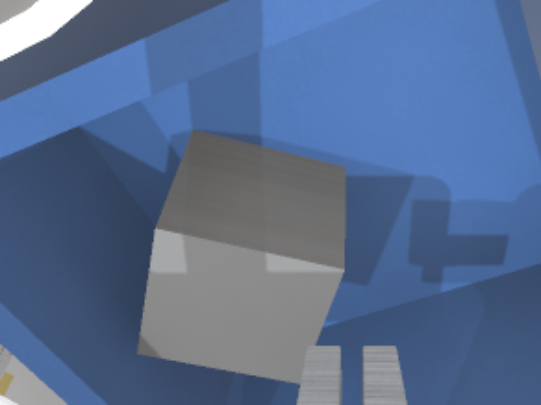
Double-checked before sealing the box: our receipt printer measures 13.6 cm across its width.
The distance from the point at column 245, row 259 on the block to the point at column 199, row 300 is 1.6 cm.
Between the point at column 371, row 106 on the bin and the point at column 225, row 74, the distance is 3.5 cm.
